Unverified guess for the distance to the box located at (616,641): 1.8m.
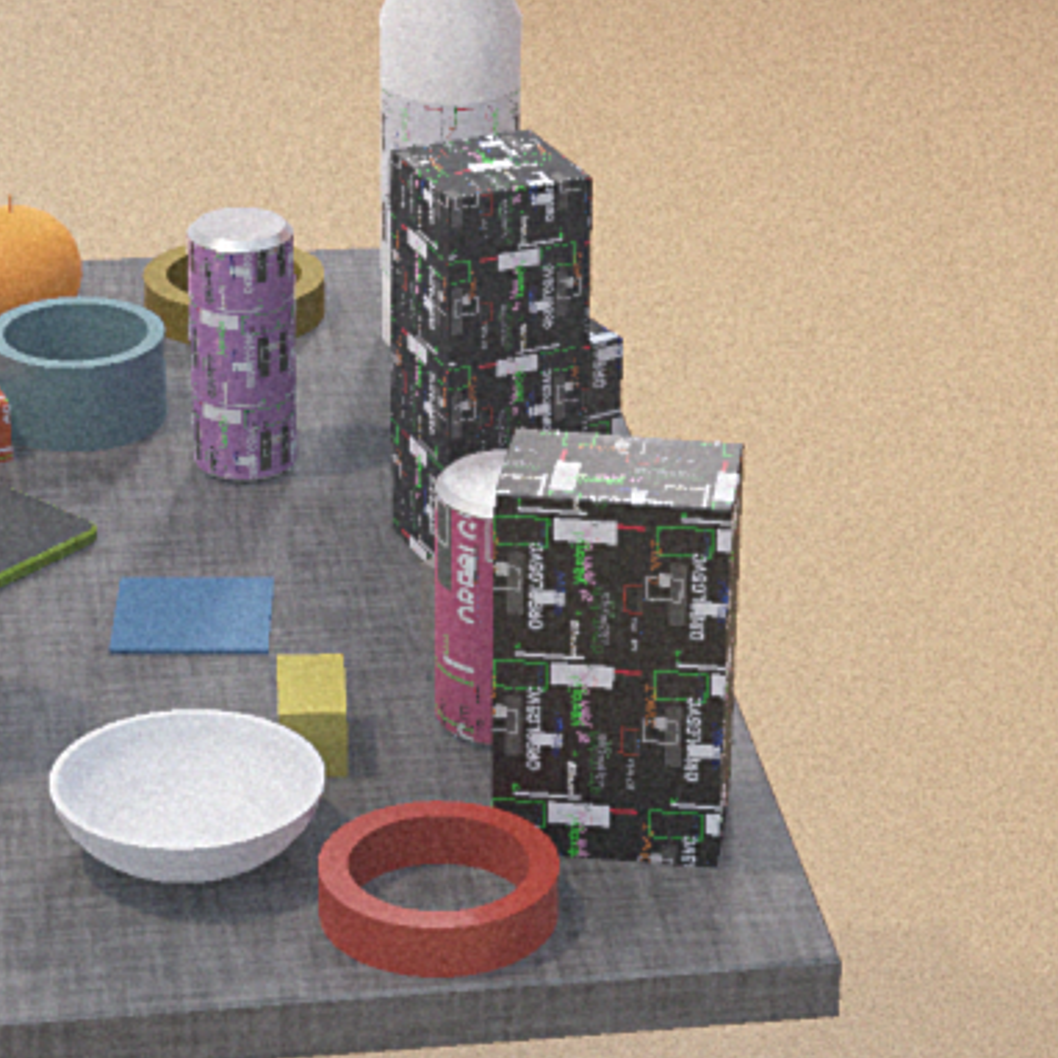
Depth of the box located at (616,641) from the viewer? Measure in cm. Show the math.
Physical size ≈ 18.1 cm
Edges: (603, 856), (620, 436)
Size in the image = sqrt((620 - 603)^2 + (856 - 436)^2) = 420 px
Focal length ≈ 3800 px
Depth = focal length * physical size / size in the image = 3800 * 18.1 / 420 = 163.8 cm
